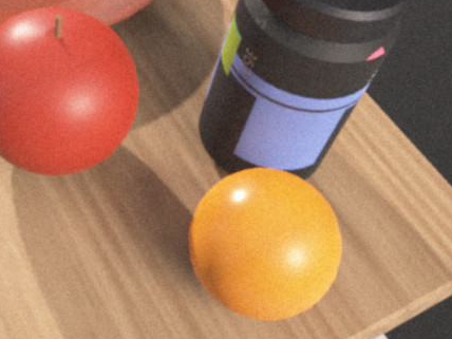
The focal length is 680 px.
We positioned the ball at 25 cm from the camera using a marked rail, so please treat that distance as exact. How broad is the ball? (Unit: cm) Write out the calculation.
Distance ≈ 25.0 cm, as given
Opposite edges: (189, 243), (340, 243)
Span in pixels = 340 − 189 = 151 px
Physical span = distance × span in pixels ÷ focal length = 25.0 × 151 ÷ 680 = 5.6 cm
